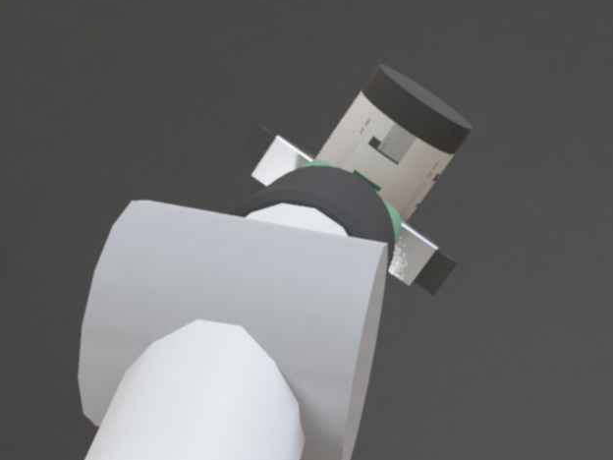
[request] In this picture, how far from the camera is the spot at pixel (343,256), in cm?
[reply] 29.3cm
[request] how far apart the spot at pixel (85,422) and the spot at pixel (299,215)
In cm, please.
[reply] 118.4cm
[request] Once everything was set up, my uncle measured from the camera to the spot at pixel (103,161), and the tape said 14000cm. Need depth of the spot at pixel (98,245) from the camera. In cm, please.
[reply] 164.8cm
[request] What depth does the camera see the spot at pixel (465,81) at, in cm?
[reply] 183.6cm
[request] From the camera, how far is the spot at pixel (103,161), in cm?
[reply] 14000cm can't be right. It looks like about 174.3cm.
